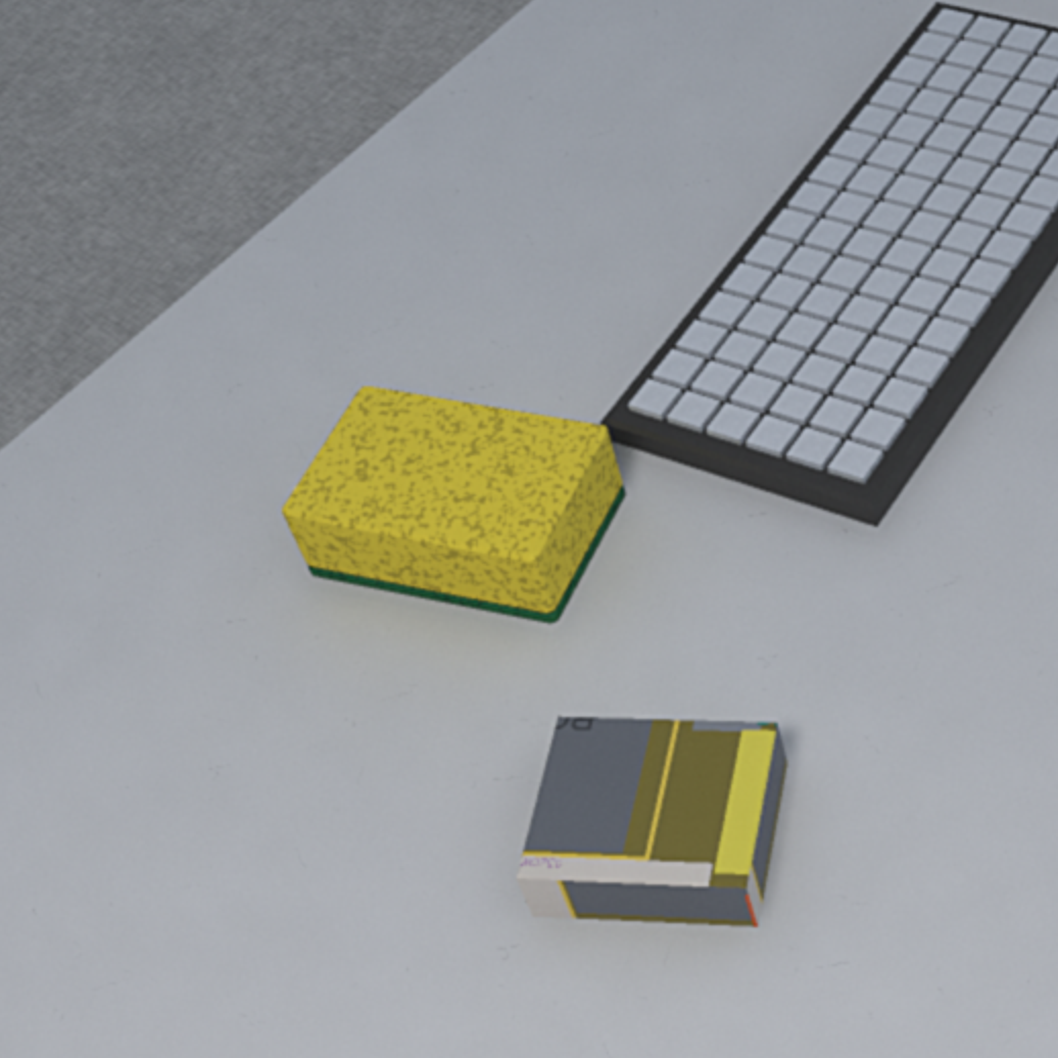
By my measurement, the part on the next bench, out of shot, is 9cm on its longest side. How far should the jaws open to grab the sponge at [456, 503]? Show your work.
Depth ≈ 89.6 cm
Edge pixels: (434, 598), (473, 404)
Size in pixels = √((473 - 434)² + (598 - 404)²) = 198 px
Focal length ≈ 2250 px
True size = depth × size in pixels / focal length = 89.6 × 198 / 2250 = 7.9 cm
